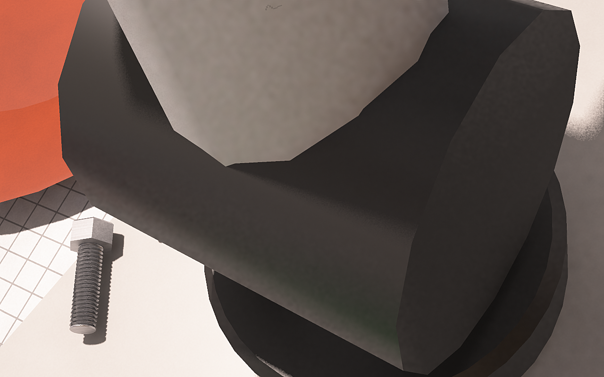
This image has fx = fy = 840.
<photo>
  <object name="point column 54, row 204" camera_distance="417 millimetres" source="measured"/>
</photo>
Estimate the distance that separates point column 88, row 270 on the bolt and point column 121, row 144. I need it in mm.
161
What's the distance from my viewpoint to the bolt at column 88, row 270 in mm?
376
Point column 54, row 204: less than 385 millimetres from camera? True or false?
False.
